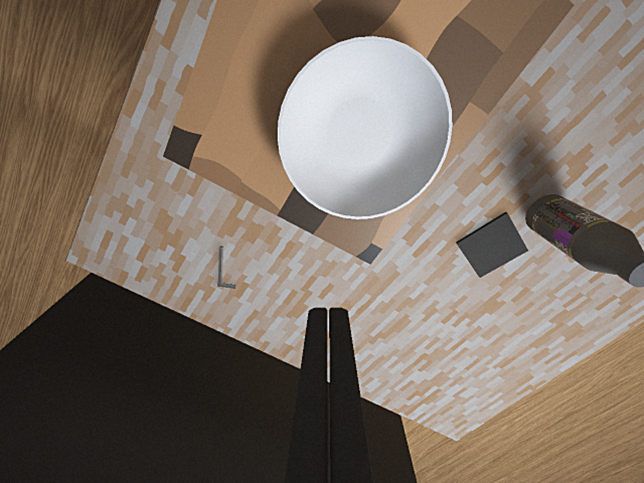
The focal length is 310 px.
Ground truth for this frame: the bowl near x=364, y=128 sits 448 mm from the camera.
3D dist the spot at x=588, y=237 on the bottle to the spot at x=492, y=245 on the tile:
145 mm
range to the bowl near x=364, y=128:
448 mm
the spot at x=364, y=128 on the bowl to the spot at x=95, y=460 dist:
698 mm
